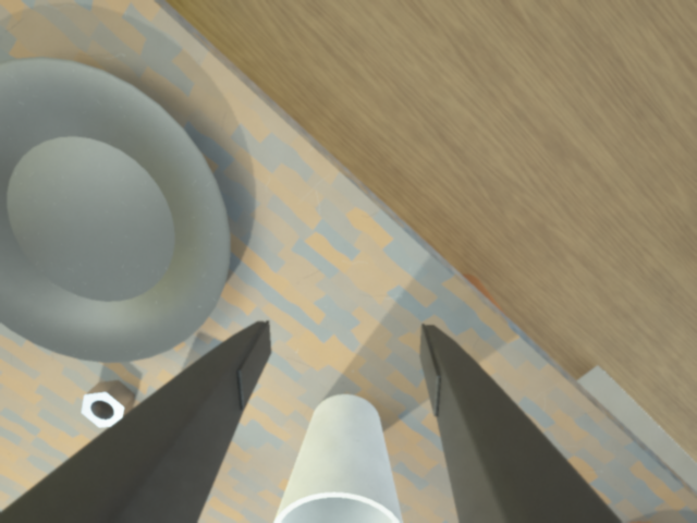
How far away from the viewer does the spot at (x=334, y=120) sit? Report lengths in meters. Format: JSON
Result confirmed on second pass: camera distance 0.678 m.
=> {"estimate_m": 0.678}
